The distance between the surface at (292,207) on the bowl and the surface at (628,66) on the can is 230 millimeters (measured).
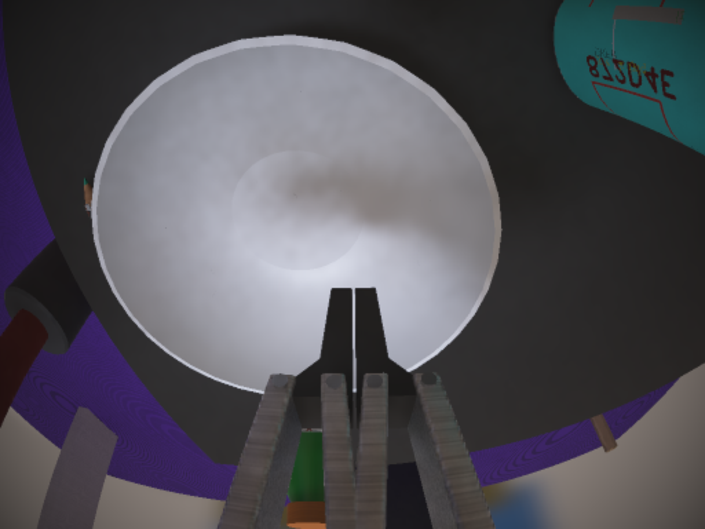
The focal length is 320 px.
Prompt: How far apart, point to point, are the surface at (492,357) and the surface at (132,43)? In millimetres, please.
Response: Roughly 455 millimeters.

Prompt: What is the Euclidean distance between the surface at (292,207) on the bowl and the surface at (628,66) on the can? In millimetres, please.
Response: 230 millimeters.

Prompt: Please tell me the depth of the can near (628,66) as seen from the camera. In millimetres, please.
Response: Roughly 100 millimeters.

